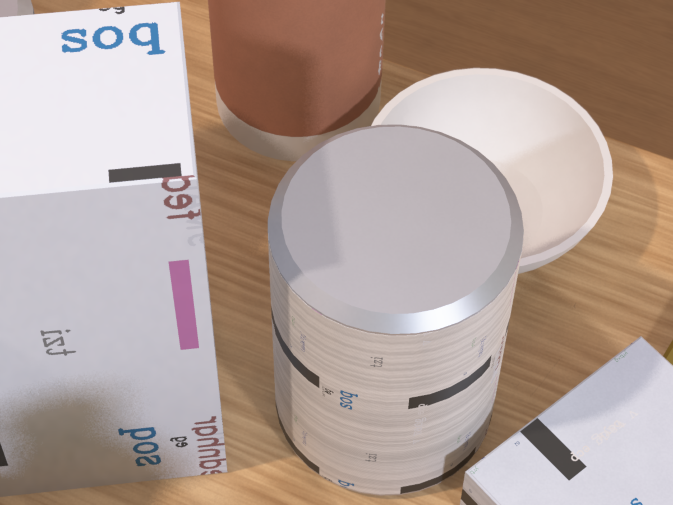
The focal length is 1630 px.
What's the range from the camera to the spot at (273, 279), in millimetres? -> Estimated at 473 mm.
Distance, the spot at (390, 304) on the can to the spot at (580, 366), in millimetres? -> I'd say 138 mm.
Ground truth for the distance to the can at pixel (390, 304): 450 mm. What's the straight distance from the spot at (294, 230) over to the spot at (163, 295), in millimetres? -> Straight line: 43 mm.
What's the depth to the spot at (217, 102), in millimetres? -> The depth is 627 mm.
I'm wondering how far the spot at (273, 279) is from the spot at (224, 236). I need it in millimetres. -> Straight line: 126 mm.
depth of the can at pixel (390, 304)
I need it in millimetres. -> The stated value is 450 mm.
